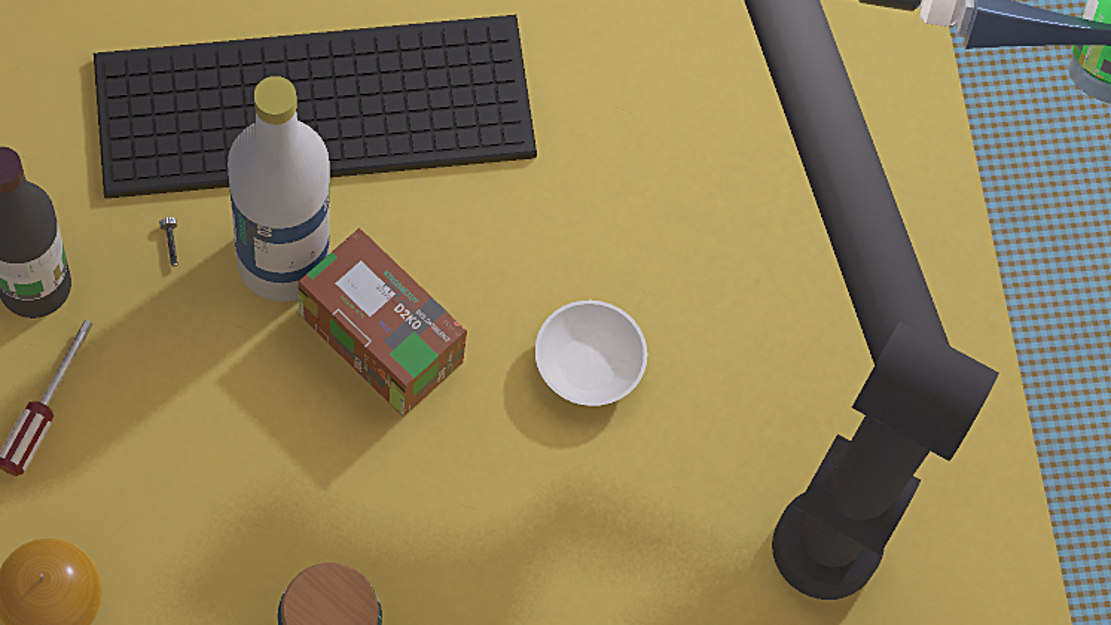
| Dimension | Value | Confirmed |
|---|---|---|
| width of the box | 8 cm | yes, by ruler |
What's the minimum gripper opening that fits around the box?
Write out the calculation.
True span = 8.0 cm, as given
No estimate is needed, so the answer is 8.0 cm.
